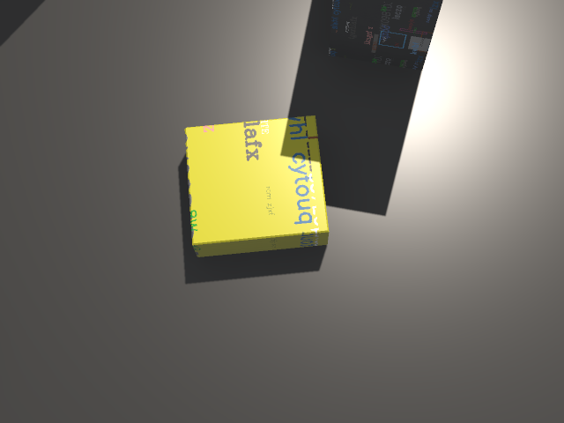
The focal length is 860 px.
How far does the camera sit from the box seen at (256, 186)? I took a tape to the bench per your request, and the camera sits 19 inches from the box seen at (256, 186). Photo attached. 19 inches
